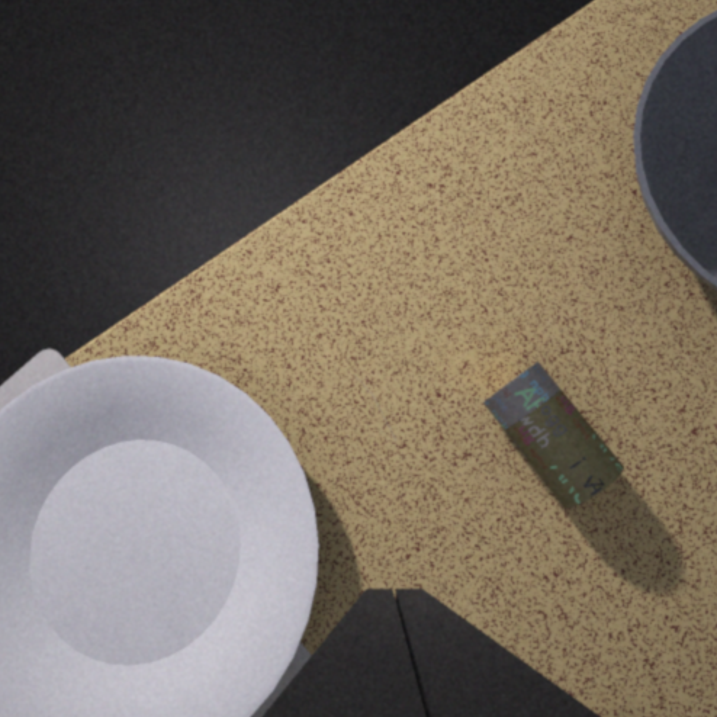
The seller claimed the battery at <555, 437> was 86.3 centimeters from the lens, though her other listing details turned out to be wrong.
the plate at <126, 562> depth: 28.9 centimeters
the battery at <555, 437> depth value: 26.2 centimeters
